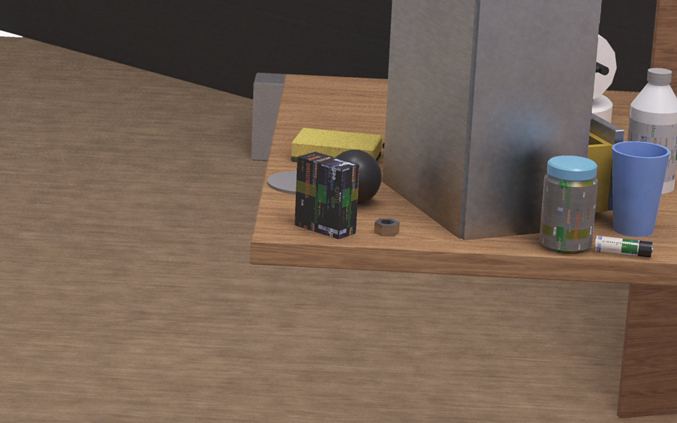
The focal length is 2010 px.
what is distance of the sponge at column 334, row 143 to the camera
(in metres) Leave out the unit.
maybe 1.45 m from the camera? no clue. 2.61
